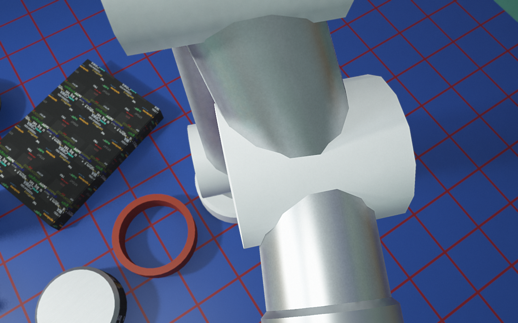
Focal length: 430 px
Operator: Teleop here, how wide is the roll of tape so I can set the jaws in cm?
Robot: 9 cm
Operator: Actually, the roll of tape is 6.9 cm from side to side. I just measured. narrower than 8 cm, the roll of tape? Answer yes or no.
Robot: yes
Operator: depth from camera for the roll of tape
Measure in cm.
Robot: 37.2 cm
